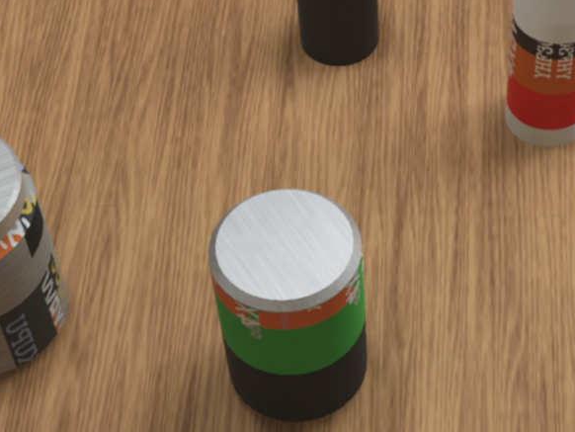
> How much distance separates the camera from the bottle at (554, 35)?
819 millimeters
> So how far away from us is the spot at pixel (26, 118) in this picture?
933 millimeters
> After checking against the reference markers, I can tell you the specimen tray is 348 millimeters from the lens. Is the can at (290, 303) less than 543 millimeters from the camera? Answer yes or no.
no
